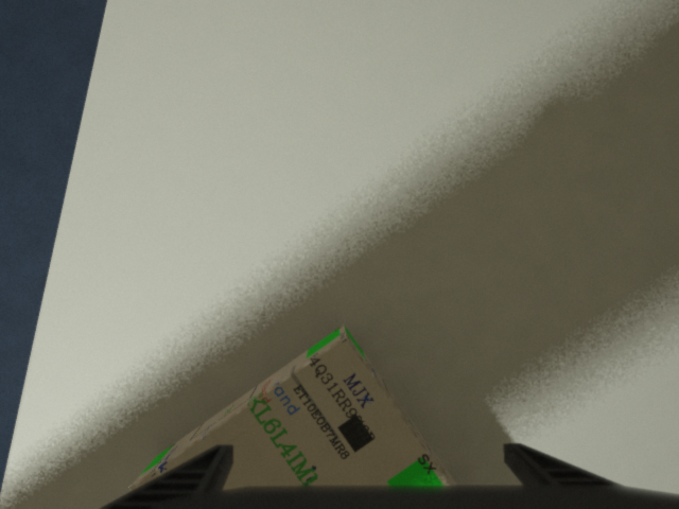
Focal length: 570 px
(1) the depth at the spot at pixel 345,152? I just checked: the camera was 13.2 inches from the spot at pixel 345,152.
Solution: 13.2 inches
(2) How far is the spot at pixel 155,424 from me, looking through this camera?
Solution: roughly 13.1 inches
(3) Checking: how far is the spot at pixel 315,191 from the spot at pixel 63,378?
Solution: roughly 7.4 inches
